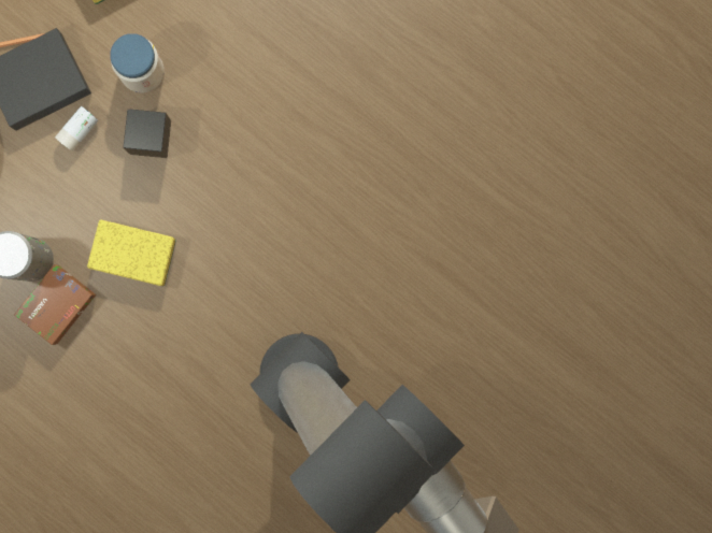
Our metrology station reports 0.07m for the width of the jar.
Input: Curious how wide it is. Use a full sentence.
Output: The width across the jar works out to 0.07m.
